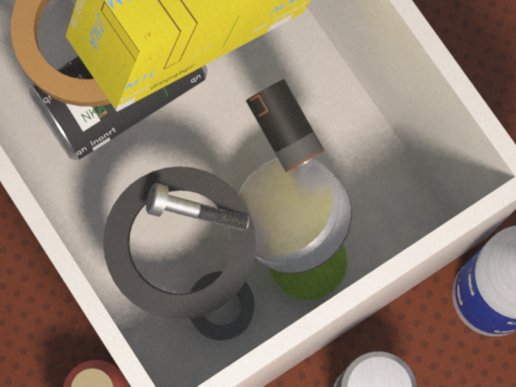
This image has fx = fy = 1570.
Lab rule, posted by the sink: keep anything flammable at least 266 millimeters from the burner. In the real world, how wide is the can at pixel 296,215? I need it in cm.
about 7.3cm
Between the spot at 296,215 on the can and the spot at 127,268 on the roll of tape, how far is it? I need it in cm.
about 13cm
